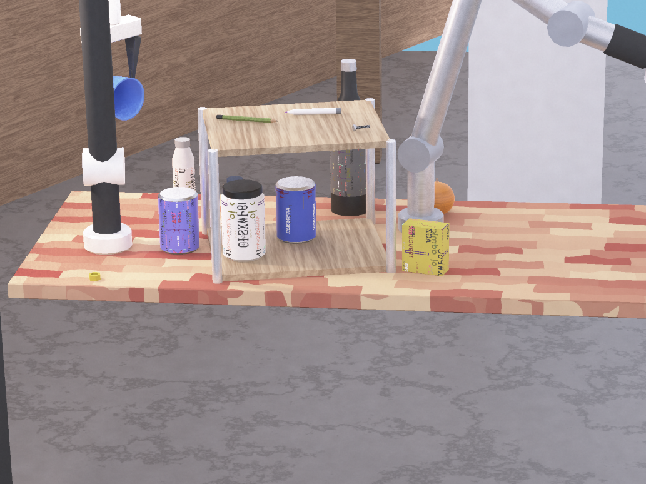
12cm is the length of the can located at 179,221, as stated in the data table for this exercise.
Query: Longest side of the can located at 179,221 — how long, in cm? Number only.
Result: 12
